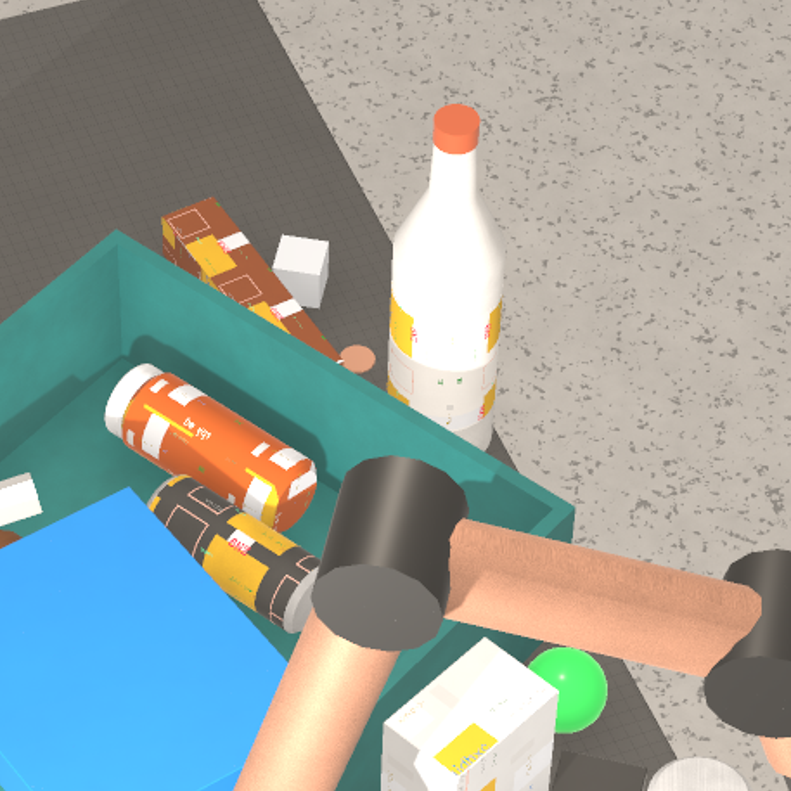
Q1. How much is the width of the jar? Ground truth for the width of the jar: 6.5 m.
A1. It looks closer to 0.05 m, so I'd double-check that 6.5 m.

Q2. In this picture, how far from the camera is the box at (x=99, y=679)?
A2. 2.22 m

